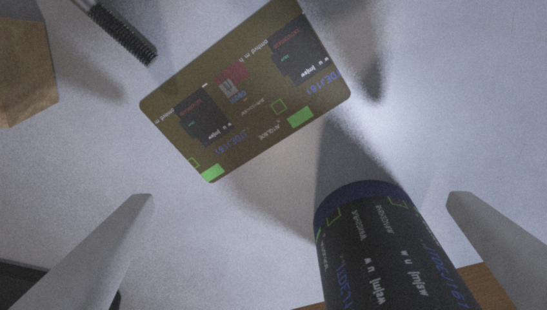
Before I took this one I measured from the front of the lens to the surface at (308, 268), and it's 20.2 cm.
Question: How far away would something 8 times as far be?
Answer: 161.6 cm

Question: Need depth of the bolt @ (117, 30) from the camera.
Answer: roughly 12.9 cm

